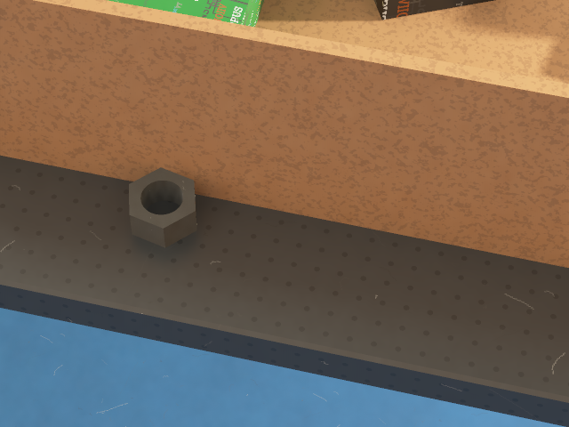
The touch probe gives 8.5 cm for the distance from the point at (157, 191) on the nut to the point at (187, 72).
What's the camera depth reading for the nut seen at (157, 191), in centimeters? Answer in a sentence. The nut seen at (157, 191) is at a depth of 61.9 cm.
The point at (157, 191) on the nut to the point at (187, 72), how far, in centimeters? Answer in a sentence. The point at (157, 191) on the nut and the point at (187, 72) are 8.5 cm apart.
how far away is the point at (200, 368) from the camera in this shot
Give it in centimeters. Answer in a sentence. Relative to the camera, the point at (200, 368) sits at a depth of 141.1 cm.
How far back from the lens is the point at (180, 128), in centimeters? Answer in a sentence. The scene depth at the point at (180, 128) is 58.8 cm.
